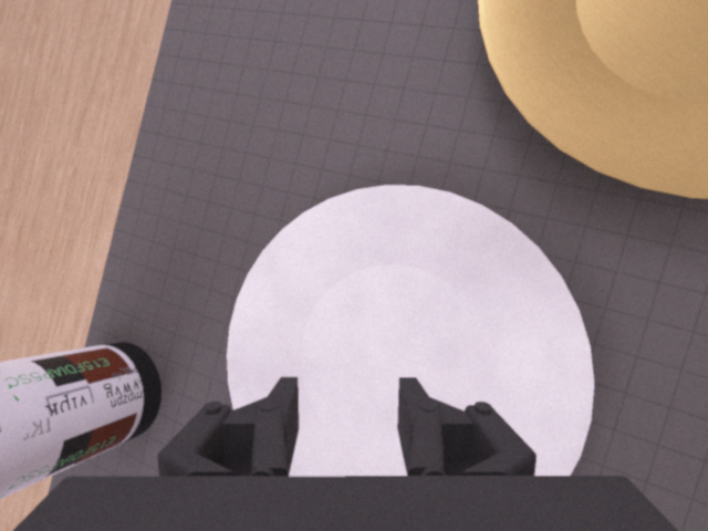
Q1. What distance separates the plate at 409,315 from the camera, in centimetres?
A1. approx. 20.6 cm

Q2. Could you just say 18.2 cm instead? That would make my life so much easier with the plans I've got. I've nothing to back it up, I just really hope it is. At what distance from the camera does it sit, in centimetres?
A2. approx. 20.6 cm

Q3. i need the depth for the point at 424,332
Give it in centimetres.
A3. approx. 20.3 cm

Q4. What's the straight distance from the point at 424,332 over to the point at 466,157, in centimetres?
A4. approx. 9.4 cm

